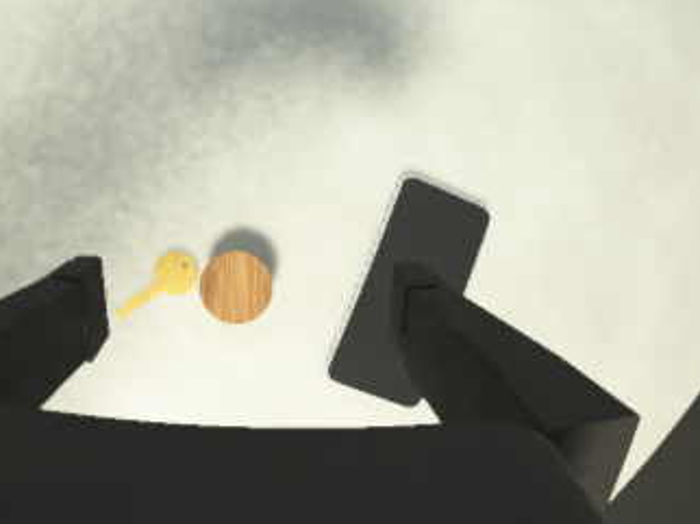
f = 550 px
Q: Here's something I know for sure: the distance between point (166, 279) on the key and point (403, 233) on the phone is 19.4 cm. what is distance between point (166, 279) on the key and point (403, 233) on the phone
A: 19.4 cm
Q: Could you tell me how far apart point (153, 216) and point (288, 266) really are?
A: 11.7 cm
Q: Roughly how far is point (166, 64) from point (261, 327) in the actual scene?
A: 23.5 cm
